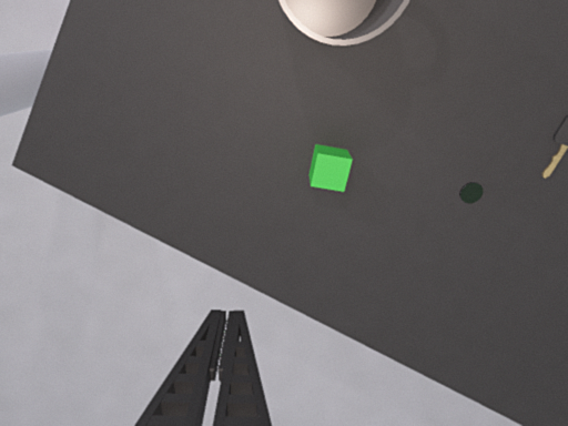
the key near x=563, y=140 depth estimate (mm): 348
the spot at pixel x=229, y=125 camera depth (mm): 347
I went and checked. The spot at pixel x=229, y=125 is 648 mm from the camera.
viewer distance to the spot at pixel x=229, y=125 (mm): 648
